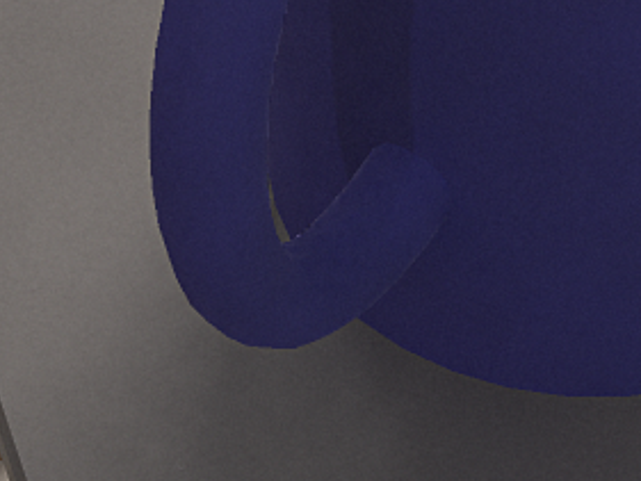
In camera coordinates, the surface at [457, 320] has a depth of 30.1 centimetres.
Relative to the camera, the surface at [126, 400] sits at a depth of 30.5 centimetres.
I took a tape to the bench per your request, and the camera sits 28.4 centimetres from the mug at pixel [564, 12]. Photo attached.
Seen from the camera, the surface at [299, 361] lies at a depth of 33.4 centimetres.
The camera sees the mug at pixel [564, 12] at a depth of 28.4 centimetres.
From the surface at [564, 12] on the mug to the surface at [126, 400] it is 7.7 centimetres.
